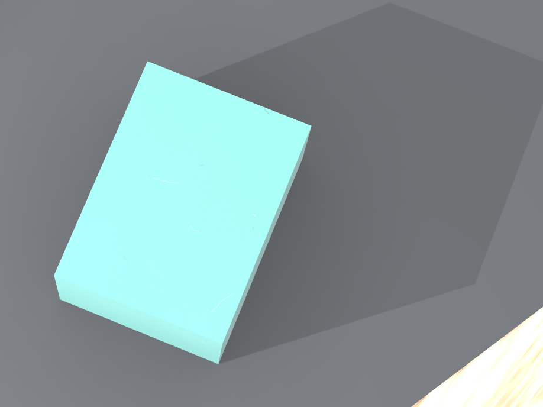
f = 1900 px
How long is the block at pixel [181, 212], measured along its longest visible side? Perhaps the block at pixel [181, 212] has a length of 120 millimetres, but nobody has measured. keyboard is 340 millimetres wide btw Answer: Along its longest axis, the block at pixel [181, 212] measures 70 millimetres.
